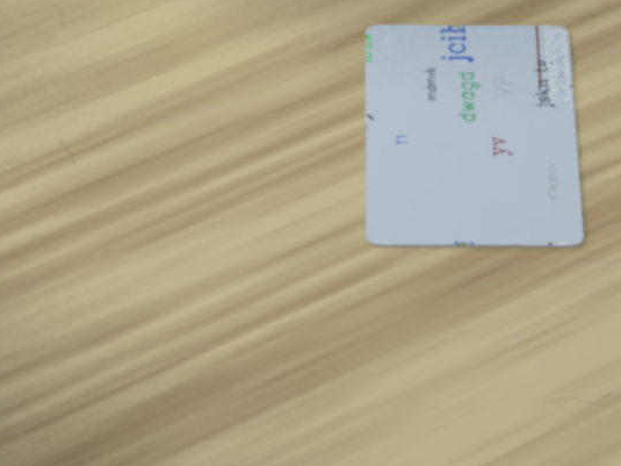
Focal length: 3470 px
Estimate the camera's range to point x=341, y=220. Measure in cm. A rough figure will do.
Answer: 87
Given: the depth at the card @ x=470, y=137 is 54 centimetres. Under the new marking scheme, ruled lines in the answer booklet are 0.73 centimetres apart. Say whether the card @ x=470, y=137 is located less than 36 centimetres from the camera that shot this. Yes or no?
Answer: no
